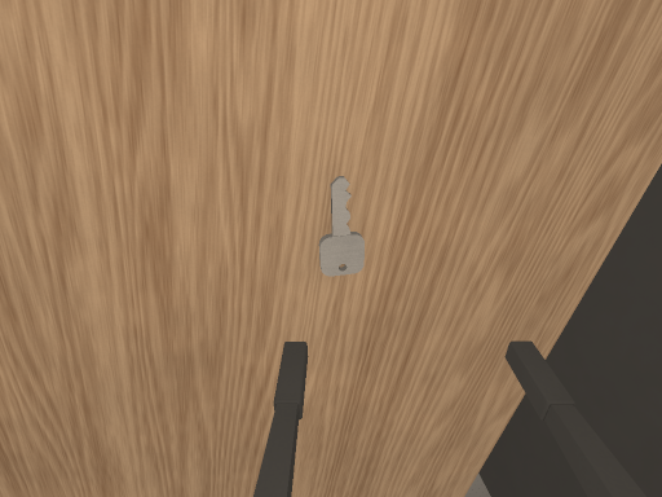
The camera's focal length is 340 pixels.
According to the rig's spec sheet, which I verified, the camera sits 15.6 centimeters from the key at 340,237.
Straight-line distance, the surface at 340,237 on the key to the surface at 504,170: 8.2 centimeters.
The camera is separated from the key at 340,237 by 15.6 centimeters.
